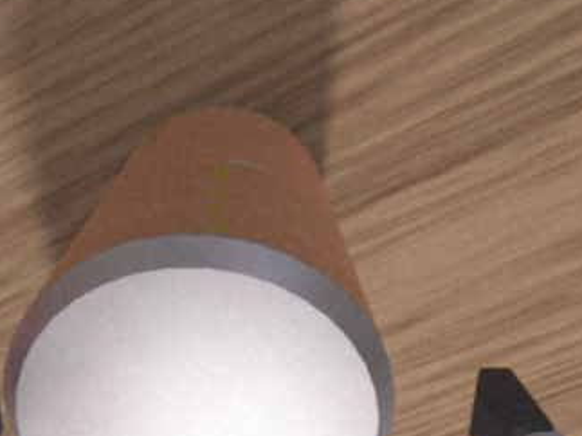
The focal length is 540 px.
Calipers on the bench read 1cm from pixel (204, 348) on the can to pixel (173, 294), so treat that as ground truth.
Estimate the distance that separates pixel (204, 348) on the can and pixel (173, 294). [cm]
1cm
